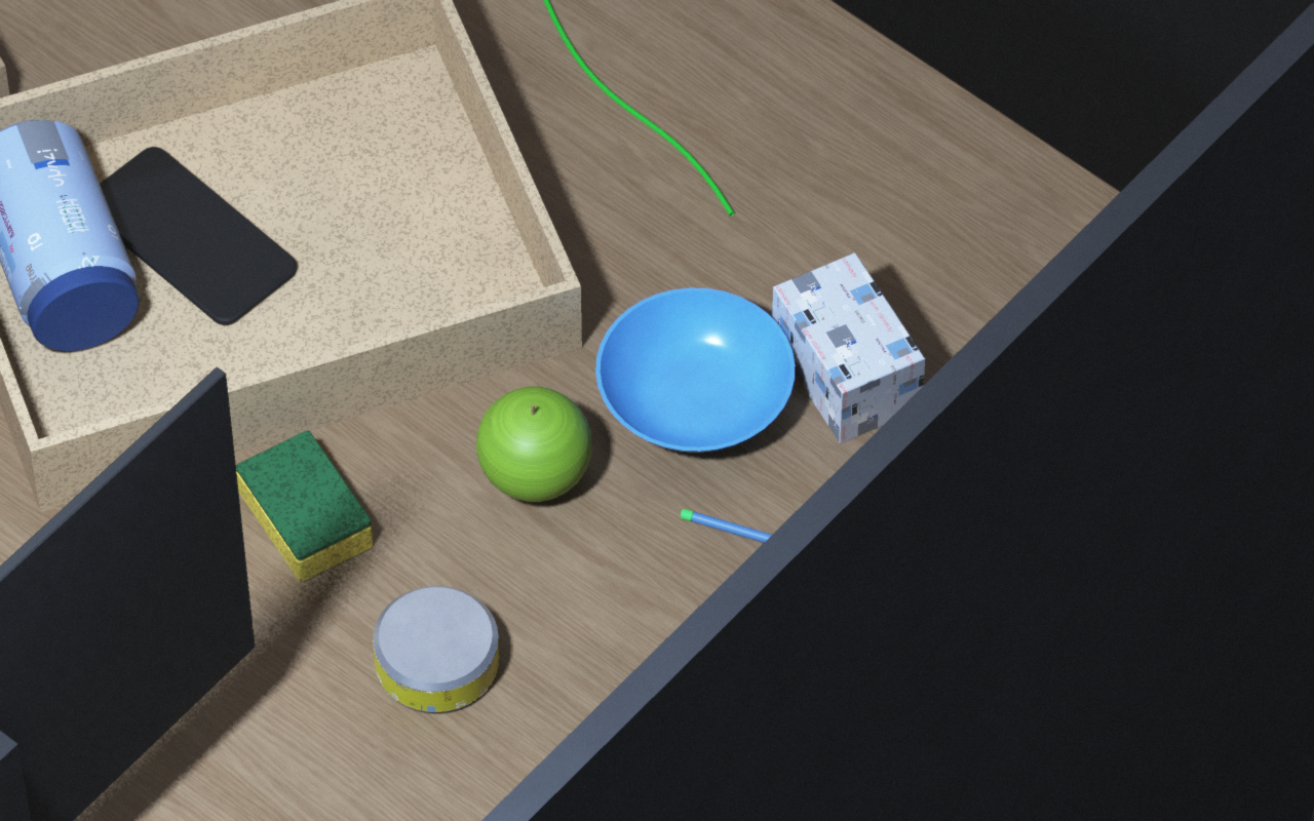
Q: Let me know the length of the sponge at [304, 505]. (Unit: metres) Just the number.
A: 0.1
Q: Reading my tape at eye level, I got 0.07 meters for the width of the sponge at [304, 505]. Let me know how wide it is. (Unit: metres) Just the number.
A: 0.07
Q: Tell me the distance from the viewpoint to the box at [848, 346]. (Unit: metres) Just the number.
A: 4.41
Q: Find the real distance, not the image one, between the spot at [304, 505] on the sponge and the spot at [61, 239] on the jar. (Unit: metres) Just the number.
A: 0.29
